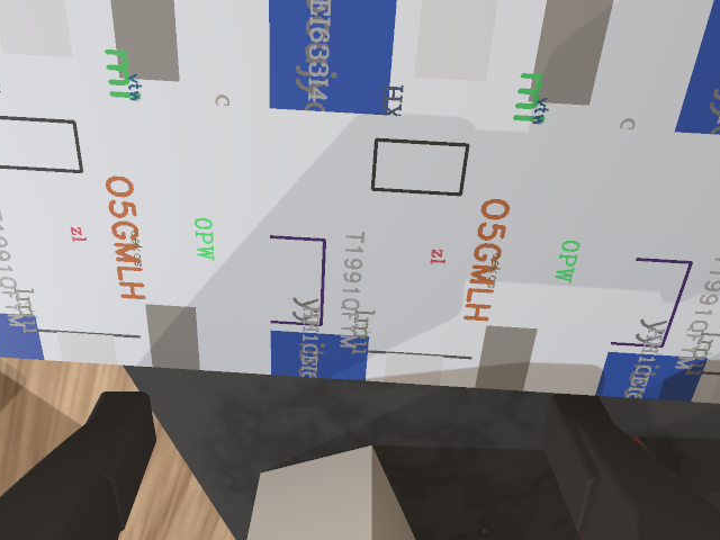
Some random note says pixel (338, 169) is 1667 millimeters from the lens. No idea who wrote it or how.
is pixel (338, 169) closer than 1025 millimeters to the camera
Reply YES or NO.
YES
